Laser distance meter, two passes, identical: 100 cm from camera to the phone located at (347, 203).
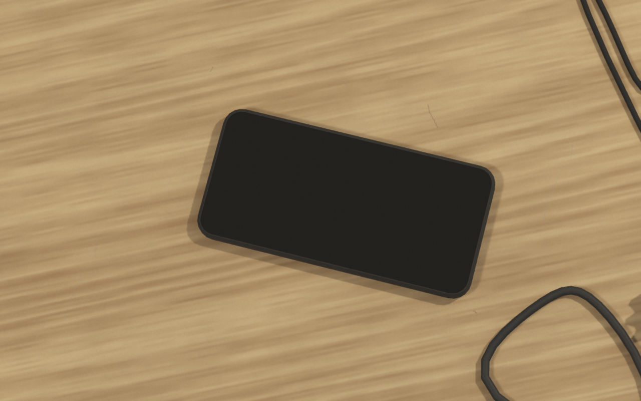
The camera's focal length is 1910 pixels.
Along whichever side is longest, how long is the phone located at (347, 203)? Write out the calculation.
Depth = 100.0 cm (as stated)
Opposite edges: (210, 169), (483, 236)
Apparent span = sqrt((483 - 210)**2 + (236 - 169)**2) = 281 px
Physical span = depth * apparent span / focal length = 100.0 * 281 / 1910 = 14.7 cm
